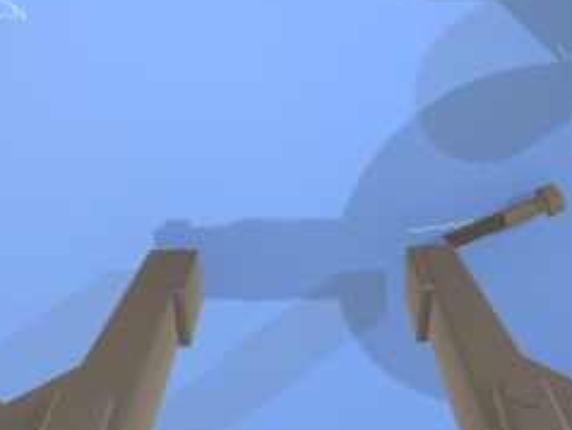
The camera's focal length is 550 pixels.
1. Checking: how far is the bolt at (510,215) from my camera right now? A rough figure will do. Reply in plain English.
The z-distance from the camera to the bolt at (510,215) is 11 centimeters.
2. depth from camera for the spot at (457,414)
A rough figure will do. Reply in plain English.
The depth of the spot at (457,414) is 8 centimeters.
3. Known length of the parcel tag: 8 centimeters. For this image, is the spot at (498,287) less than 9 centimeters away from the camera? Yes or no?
No
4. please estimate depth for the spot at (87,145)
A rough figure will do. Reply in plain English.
Relative to the camera, the spot at (87,145) sits at a depth of 11 centimeters.
